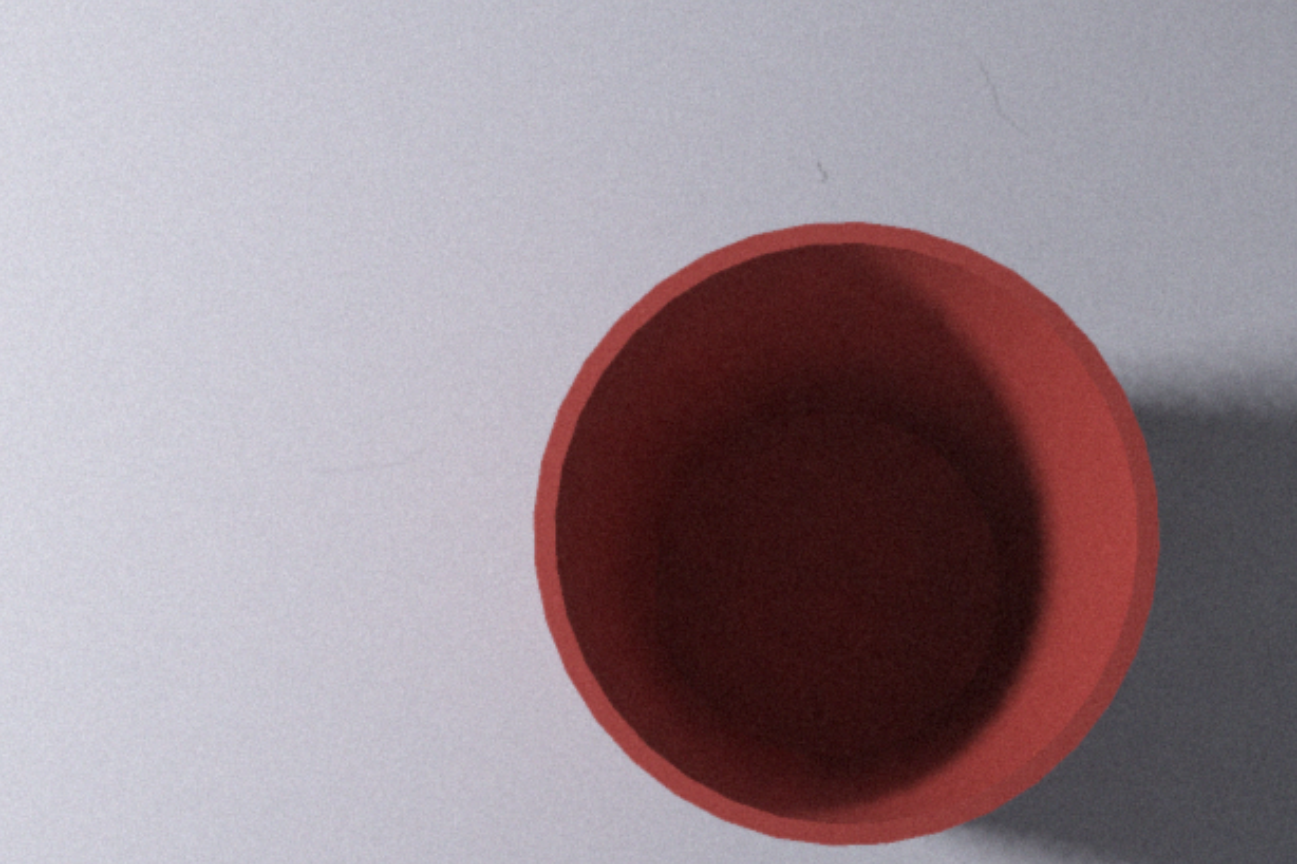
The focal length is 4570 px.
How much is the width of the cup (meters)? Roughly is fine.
I'd put it at 0.09 m.
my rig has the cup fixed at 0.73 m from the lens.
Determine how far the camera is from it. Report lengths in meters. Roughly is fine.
The depth is 0.73 m.
